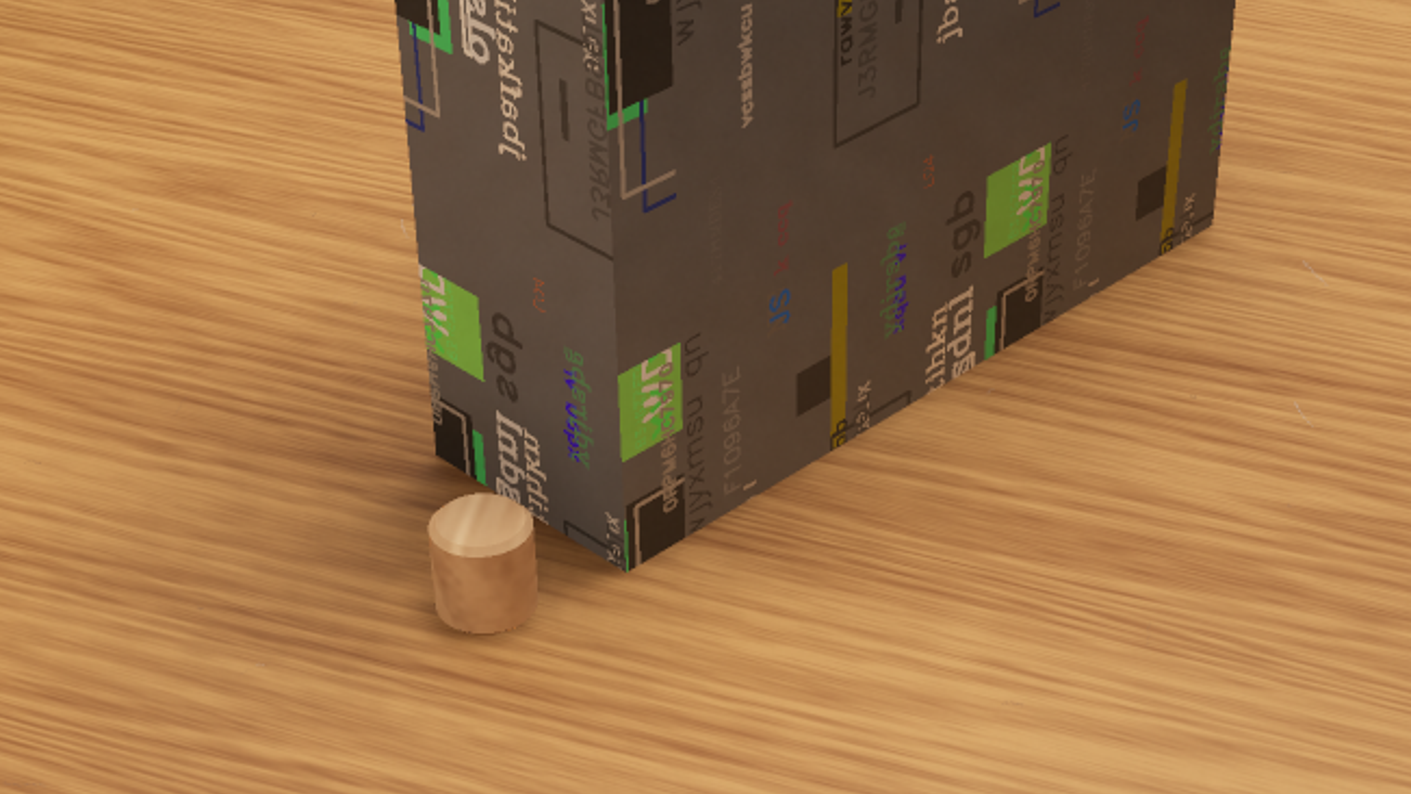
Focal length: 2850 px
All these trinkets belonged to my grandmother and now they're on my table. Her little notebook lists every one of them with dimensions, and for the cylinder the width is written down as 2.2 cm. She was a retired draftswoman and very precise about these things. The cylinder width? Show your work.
Real span = 2.2 cm (as stated)
There's nothing to calculate: the width is 2.2 cm.
